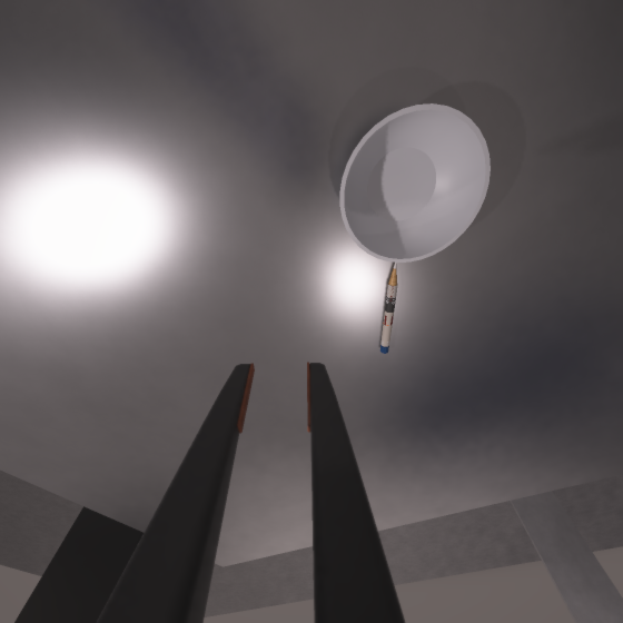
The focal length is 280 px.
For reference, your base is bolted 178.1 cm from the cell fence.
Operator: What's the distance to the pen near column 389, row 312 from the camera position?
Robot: Roughly 28.3 cm.
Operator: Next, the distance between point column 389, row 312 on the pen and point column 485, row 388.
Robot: Roughly 18.8 cm.
